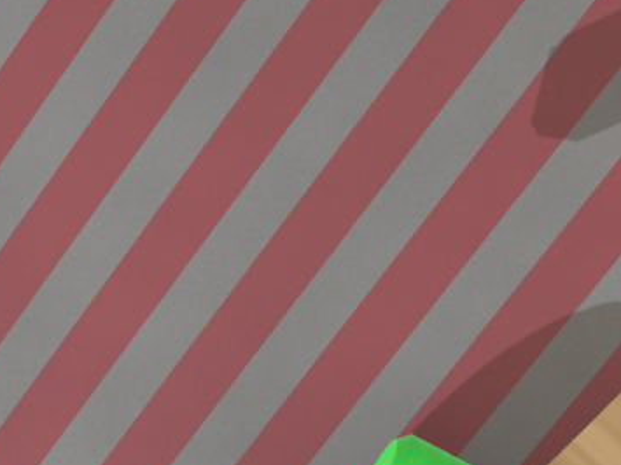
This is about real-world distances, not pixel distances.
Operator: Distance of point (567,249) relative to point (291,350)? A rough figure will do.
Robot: 5 cm
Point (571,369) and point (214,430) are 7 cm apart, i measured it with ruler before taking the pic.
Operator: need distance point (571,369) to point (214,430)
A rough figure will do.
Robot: 7 cm
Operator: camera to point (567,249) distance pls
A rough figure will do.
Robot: 18 cm
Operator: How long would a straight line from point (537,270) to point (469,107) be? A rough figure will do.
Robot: 3 cm
